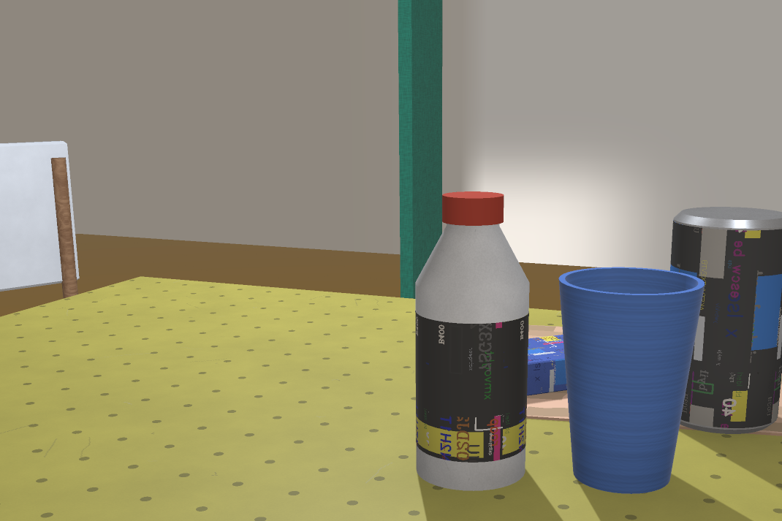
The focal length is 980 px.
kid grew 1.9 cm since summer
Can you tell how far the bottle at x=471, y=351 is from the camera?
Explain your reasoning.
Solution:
Physical span ~ 5.5 cm
Edge pixels: (415, 341), (528, 341)
Apparent span = 528 - 415 = 113 px
Distance = focal length * physical span / apparent span = 980 * 5.5 / 113 = 47.7 cm
